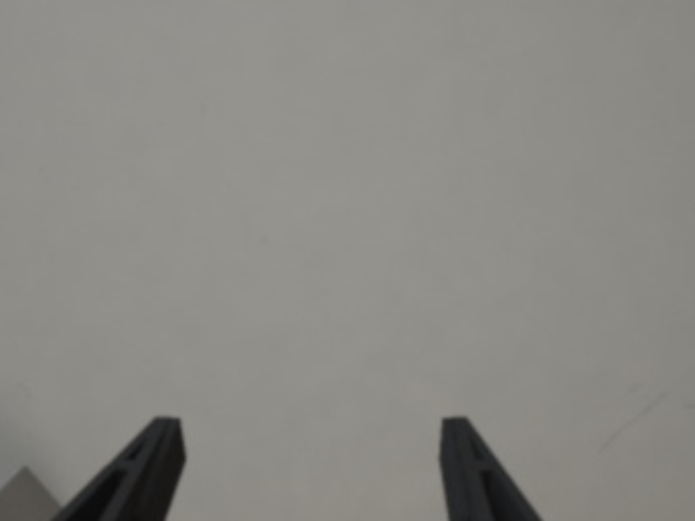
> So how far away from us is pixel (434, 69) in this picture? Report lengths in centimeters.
about 19.3cm
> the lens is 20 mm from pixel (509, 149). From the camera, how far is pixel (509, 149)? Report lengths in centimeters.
Roughly 19.8cm. The 20 mm figure must have the wrong number or unit.
